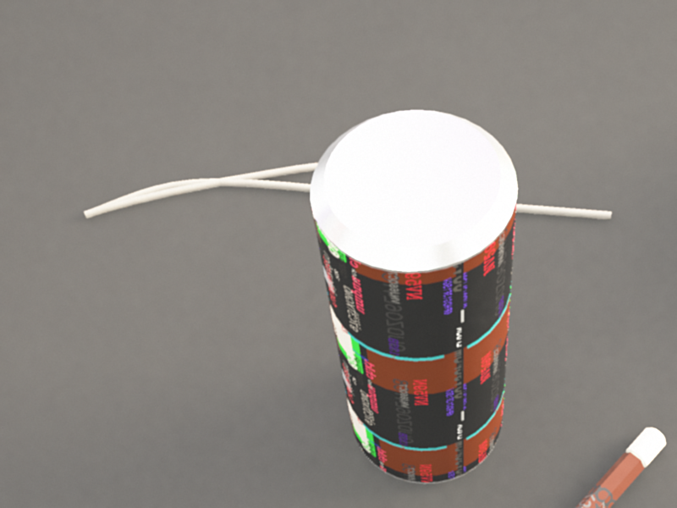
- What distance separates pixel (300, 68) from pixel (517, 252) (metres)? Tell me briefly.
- The straight-line distance between pixel (300, 68) and pixel (517, 252) is 0.14 meters.
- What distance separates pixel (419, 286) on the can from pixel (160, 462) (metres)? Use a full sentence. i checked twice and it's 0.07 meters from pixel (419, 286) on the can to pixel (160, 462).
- In the real scene, pixel (419, 286) on the can and pixel (160, 462) are separated by 0.07 meters, point to point.
